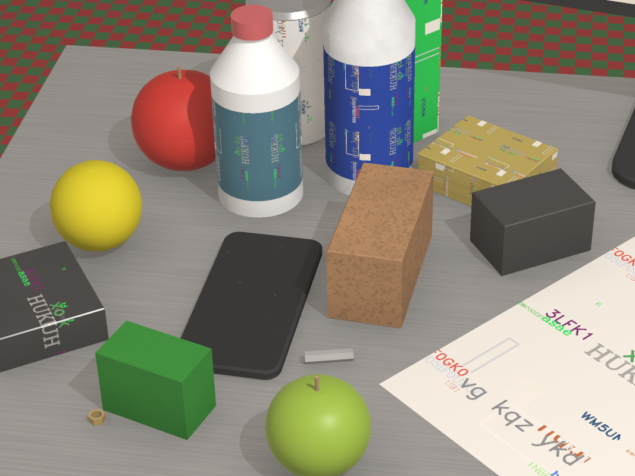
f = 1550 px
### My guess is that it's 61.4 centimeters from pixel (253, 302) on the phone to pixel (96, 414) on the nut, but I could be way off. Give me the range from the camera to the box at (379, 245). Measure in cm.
About 103.8 centimeters

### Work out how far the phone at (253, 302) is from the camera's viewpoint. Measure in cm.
About 107.2 centimeters

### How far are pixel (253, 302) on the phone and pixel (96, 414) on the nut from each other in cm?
About 14.4 centimeters

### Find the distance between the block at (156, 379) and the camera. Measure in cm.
About 95.5 centimeters

